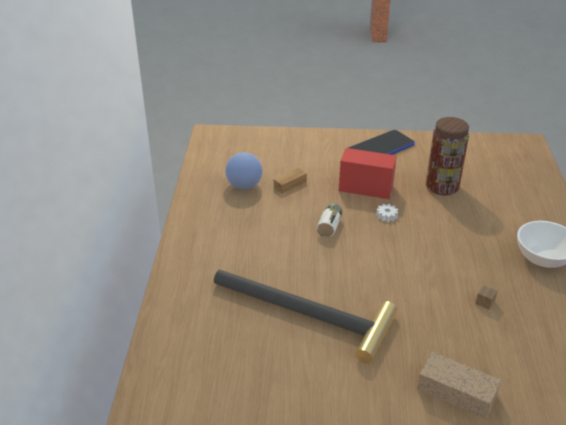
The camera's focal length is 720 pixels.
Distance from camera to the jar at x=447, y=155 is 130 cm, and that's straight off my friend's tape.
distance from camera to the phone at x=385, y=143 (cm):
149.3
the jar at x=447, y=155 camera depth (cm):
130
